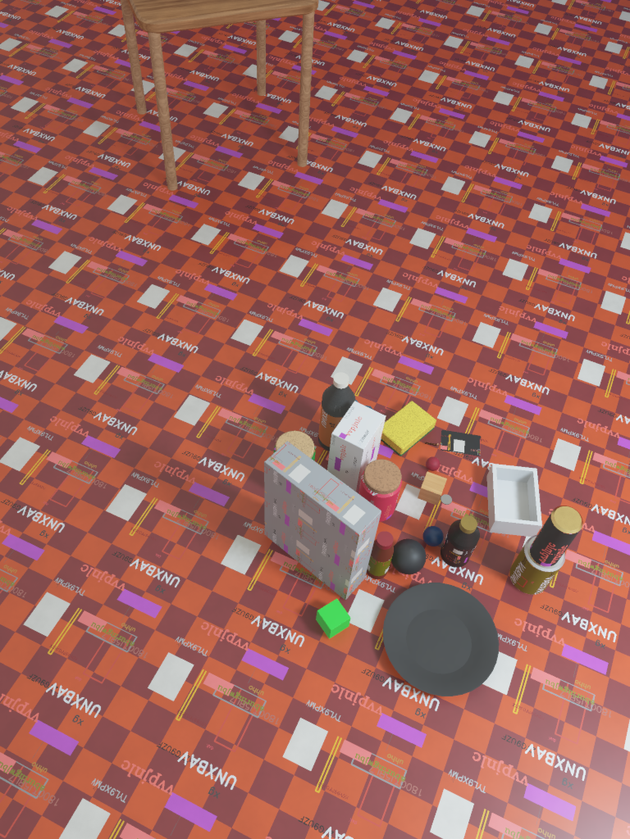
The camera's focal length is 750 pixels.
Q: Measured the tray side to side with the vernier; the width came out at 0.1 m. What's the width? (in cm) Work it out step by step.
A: Real size = 10.0 cm (from the question)
Answer: 10.0 cm
